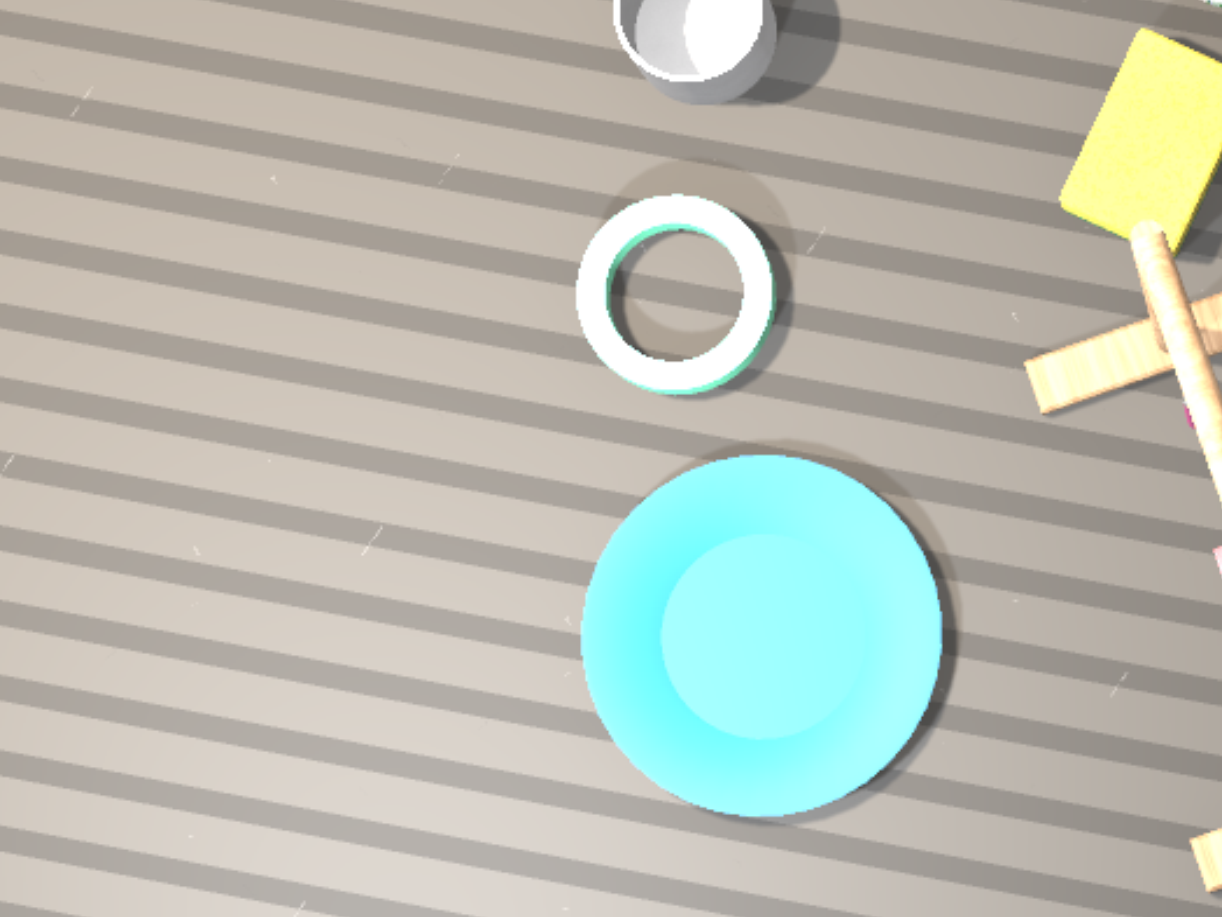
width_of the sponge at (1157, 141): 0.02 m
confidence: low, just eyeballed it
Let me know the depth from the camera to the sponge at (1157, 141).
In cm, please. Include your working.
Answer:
True span ≈ 7.0 cm
Edges: (1100, 116), (1216, 171)
Apparent span = sqrt((1216 - 1100)^2 + (171 - 116)^2) = 128 px
Focal length ≈ 6240 px
Distance from the camera = focal length * true span / apparent span = 6240 * 7.0 / 128 = 341.2 cm
